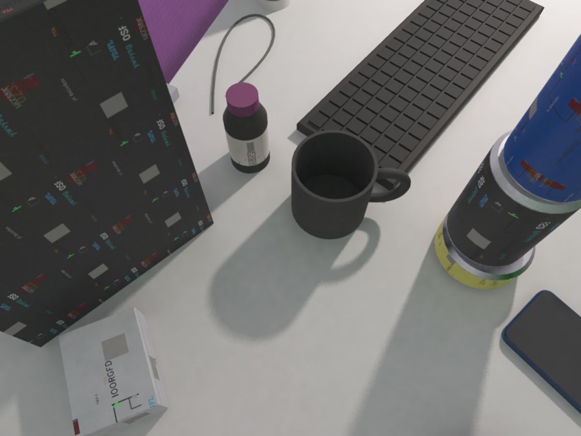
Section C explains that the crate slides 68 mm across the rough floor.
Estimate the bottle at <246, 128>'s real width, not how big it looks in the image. 42 mm
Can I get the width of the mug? 99 mm
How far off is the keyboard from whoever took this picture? 528 mm
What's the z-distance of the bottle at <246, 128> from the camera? 423 mm
